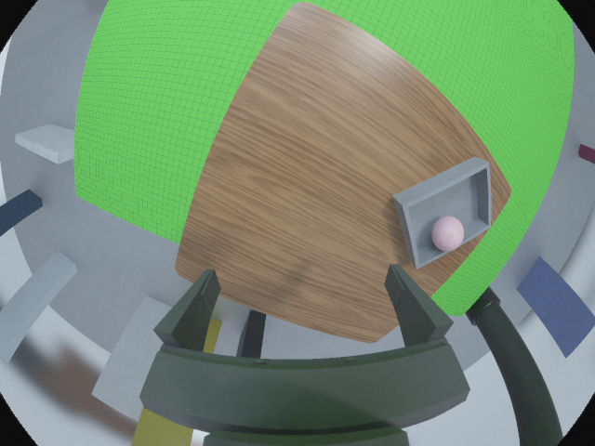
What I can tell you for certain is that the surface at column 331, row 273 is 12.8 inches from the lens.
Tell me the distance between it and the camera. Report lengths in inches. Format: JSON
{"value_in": 12.8}
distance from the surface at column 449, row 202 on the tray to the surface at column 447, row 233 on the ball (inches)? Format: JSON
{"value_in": 2.3}
